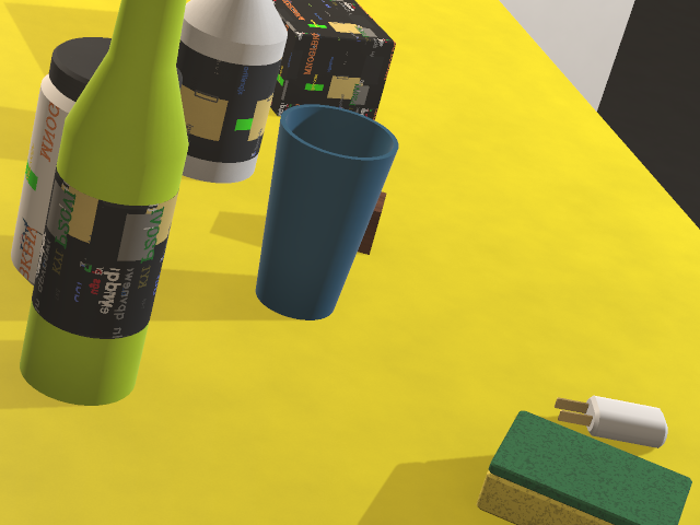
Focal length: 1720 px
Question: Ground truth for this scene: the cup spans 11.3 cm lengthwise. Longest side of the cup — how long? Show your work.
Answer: True size = 11.3 cm (given)
No estimate is needed, so the answer is 11.3 cm.
